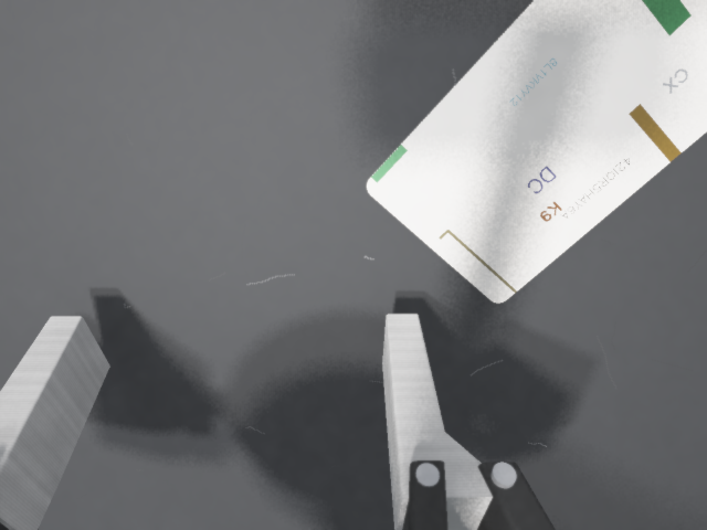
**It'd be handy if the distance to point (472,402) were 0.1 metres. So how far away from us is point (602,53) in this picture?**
Around 0.112 metres

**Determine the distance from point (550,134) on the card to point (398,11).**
Around 0.048 metres

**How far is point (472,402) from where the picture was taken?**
Around 0.157 metres

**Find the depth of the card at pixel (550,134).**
Around 0.12 metres

